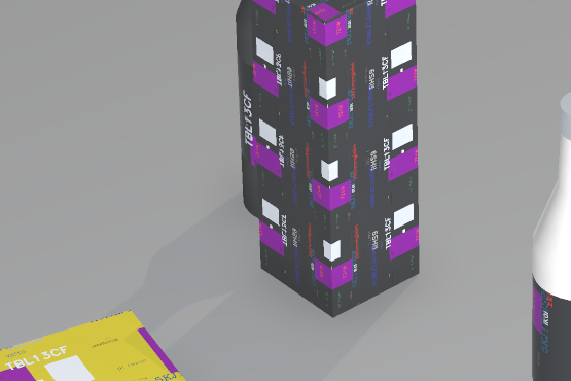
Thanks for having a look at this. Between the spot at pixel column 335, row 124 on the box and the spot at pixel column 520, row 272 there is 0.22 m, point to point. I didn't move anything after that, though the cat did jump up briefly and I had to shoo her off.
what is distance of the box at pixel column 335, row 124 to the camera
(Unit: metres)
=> That's 3.11 m.
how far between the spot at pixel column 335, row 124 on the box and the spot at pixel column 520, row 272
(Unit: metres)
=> It comes to 0.22 m.
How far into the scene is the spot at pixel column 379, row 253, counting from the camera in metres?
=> The depth is 3.21 m.
